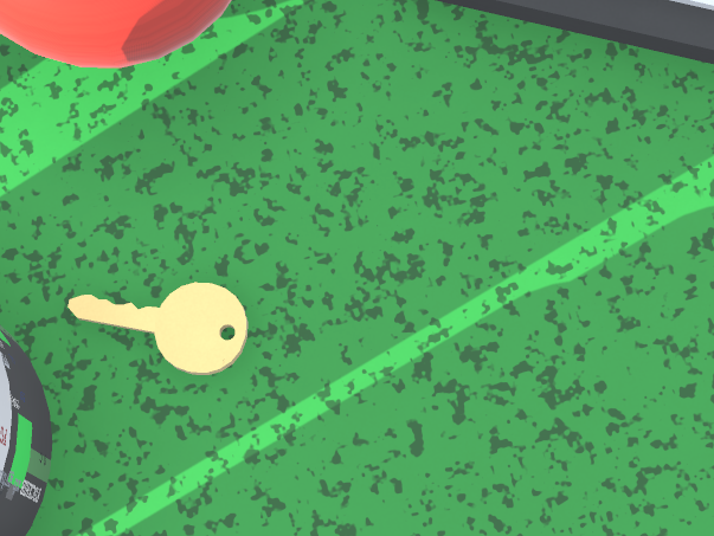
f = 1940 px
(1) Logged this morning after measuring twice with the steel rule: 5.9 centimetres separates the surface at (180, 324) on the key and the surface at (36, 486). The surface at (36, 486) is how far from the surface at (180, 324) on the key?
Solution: Straight line: 5.9 centimetres.
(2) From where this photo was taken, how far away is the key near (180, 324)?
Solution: The camera is 52.8 centimetres from the key near (180, 324).
